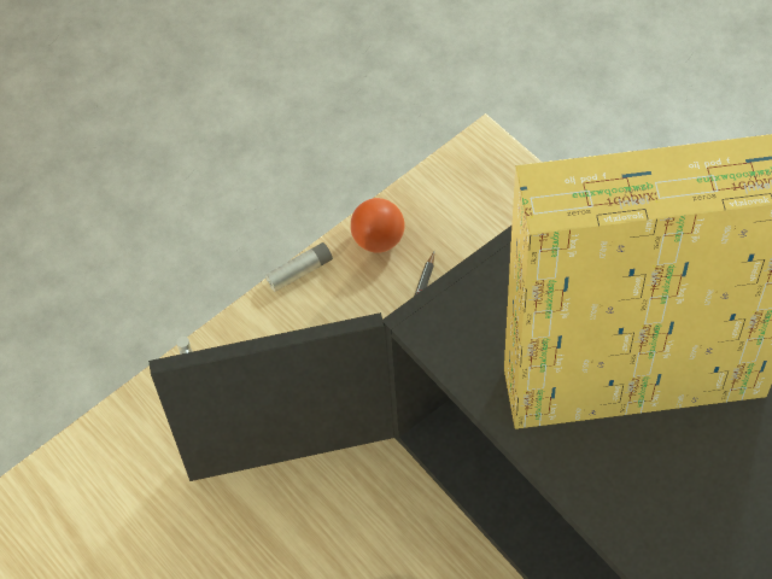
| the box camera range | 1092mm |
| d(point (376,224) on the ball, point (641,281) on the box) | 537mm |
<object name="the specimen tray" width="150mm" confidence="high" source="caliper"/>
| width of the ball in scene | 55mm |
